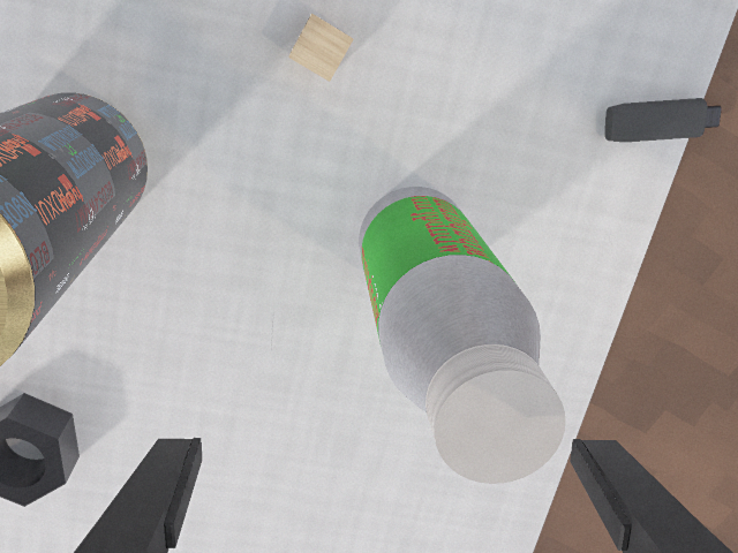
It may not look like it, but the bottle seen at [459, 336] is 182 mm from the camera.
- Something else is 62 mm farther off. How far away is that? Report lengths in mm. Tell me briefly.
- It works out to 244 mm.
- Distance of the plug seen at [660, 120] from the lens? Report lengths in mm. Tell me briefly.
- 283 mm.
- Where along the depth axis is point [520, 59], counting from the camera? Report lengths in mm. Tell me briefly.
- It's 278 mm away.
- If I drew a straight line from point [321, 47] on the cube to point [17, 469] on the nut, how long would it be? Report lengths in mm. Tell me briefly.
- I get 224 mm.
